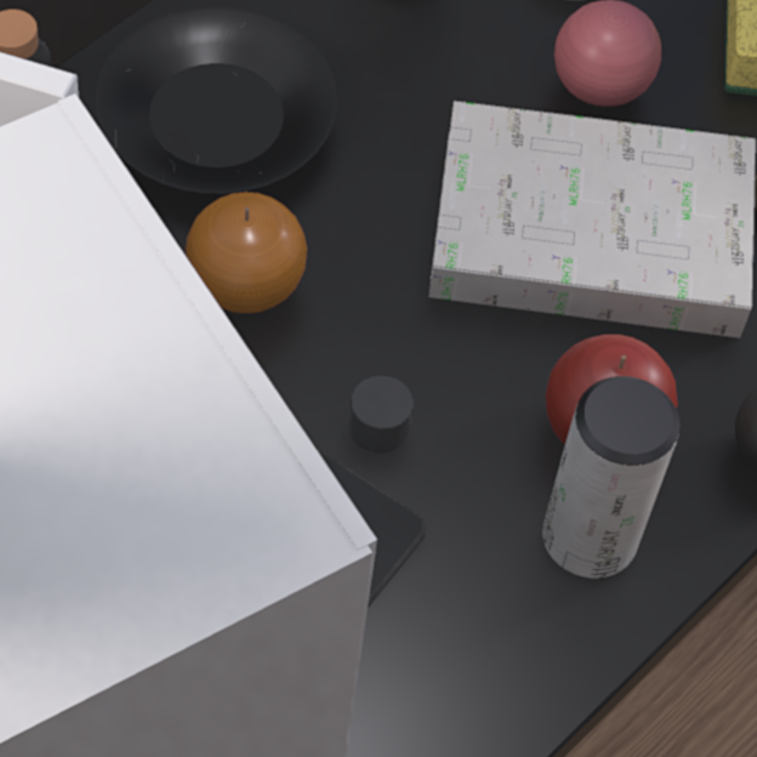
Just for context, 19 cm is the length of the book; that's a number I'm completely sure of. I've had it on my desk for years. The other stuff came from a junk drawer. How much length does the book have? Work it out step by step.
True size = 19.0 cm (given)
So the length is 19.0 cm.
